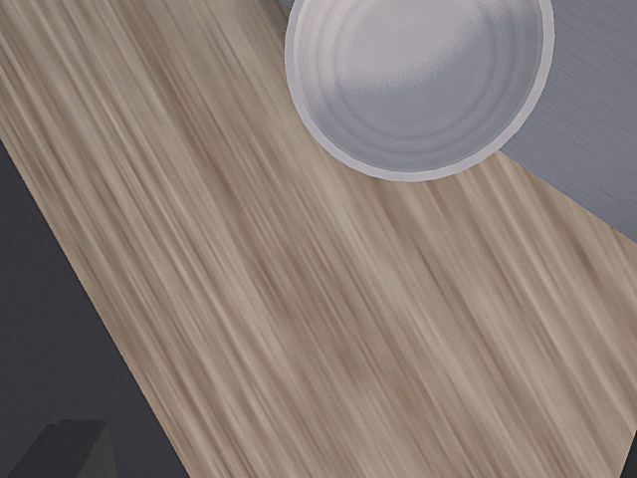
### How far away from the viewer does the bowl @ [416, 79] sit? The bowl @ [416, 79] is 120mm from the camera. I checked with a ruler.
That's 120mm.

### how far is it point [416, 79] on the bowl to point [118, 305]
I get 110mm.

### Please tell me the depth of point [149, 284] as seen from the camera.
146mm.

